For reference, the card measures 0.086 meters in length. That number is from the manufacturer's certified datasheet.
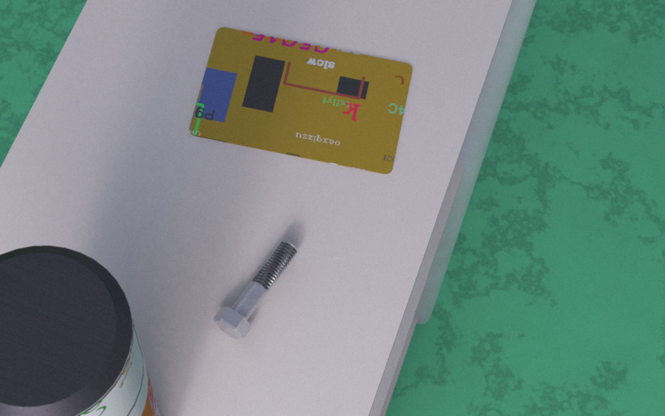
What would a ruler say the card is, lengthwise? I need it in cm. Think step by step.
Real span = 8.6 cm, as given
Answer: 8.6 cm
